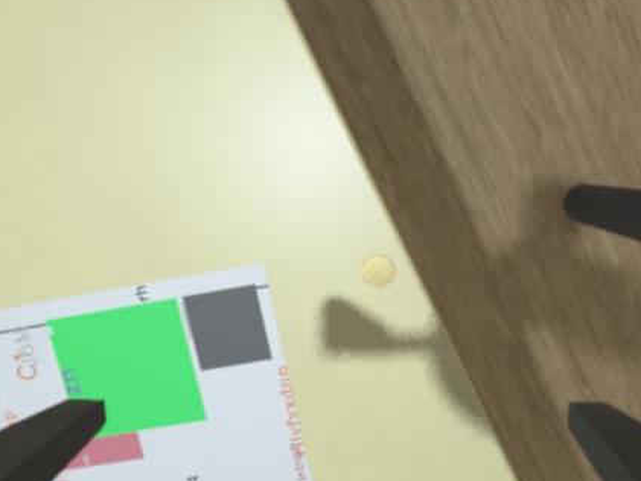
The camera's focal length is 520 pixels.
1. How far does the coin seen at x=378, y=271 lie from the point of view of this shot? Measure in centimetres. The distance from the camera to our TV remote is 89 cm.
30.9 centimetres
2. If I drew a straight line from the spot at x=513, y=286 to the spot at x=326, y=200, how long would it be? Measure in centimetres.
99.1 centimetres
